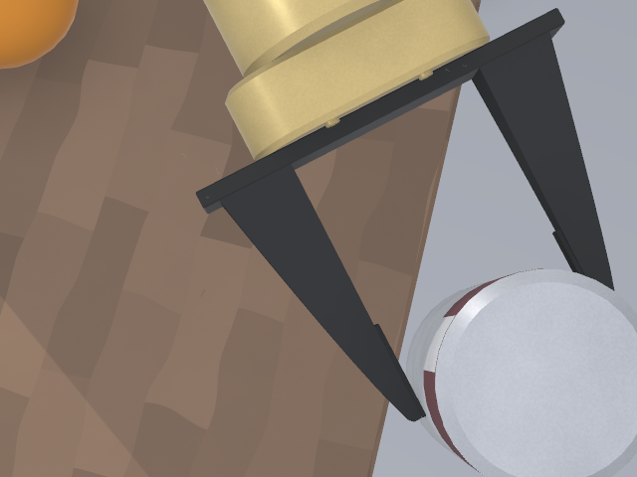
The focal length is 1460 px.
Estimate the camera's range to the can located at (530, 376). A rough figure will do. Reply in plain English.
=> The range from the camera to the can located at (530, 376) is 42 centimetres.
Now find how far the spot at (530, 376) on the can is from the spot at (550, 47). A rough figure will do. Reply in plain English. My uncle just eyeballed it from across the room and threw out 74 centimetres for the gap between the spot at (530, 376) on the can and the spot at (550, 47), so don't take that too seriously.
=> Between the spot at (530, 376) on the can and the spot at (550, 47), the distance is 12 centimetres.
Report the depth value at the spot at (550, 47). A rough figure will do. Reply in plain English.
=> The depth of the spot at (550, 47) is 48 centimetres.
